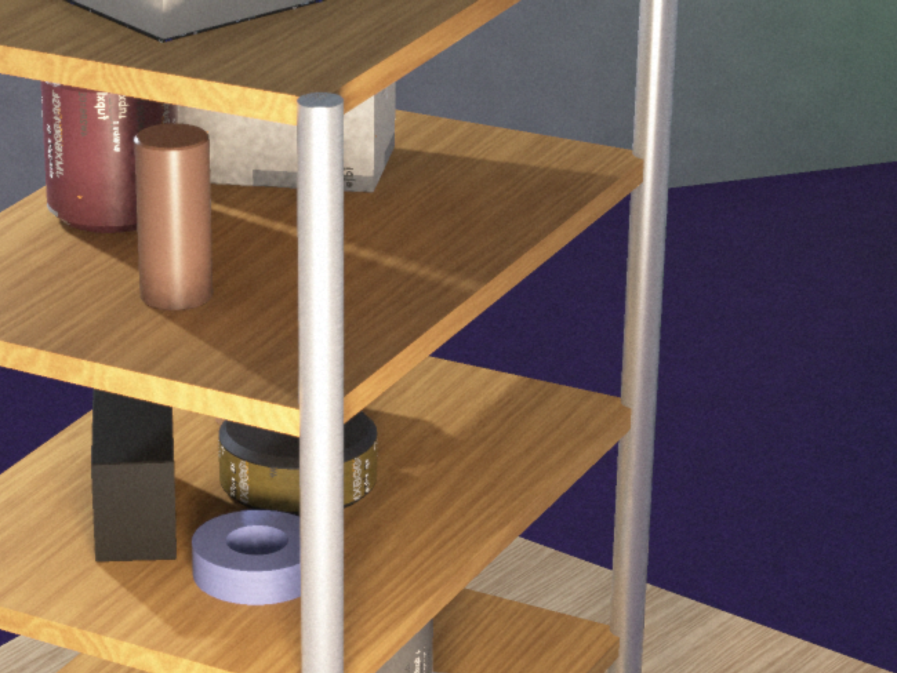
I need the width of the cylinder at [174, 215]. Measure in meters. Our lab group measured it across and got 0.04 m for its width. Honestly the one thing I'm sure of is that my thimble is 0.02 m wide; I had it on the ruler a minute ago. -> 0.04 m
